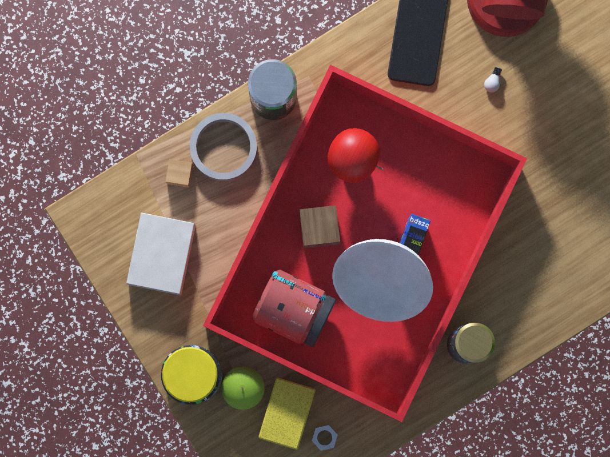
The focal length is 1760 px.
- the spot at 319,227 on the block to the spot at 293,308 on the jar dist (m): 0.12
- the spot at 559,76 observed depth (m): 2.5
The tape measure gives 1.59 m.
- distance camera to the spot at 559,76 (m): 1.59
